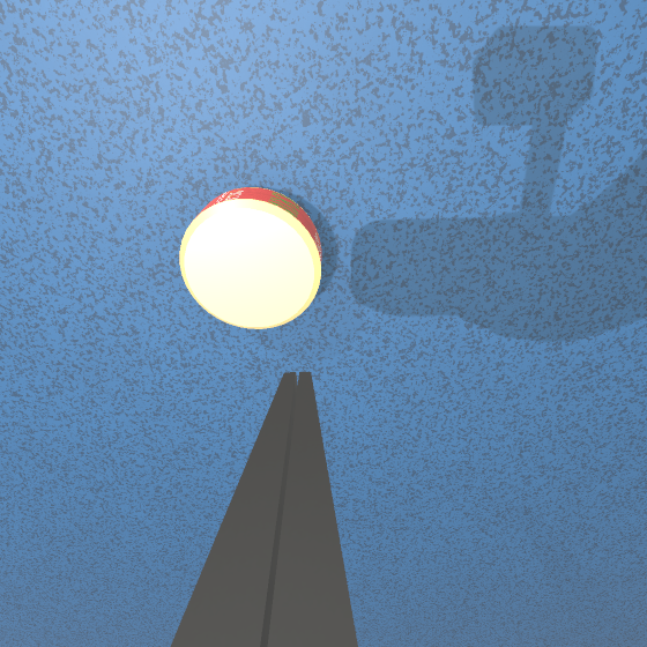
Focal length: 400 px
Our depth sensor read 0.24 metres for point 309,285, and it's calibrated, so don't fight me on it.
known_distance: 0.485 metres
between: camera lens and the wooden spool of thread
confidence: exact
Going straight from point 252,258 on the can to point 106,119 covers 0.111 metres.
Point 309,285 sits 0.24 metres from the camera.
